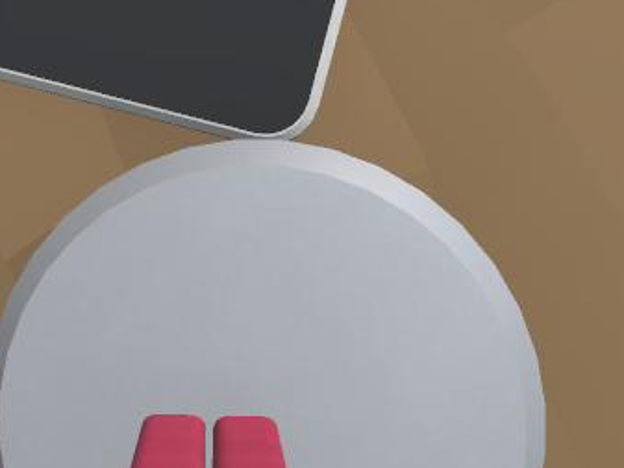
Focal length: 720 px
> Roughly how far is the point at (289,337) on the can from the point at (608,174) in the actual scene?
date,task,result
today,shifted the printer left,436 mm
Around 73 mm.
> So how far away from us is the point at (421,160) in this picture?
Around 140 mm.
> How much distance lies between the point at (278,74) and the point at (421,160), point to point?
Around 32 mm.
